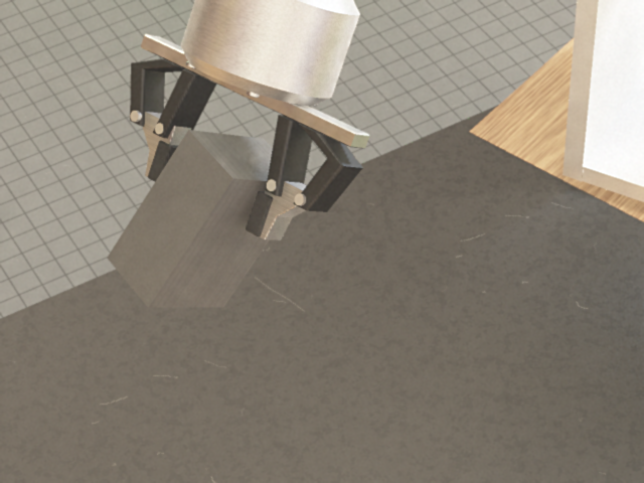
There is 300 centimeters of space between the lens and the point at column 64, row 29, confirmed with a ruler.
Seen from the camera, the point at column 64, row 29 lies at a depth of 300 centimeters.
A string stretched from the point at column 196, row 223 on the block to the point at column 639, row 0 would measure 71.2 centimeters.
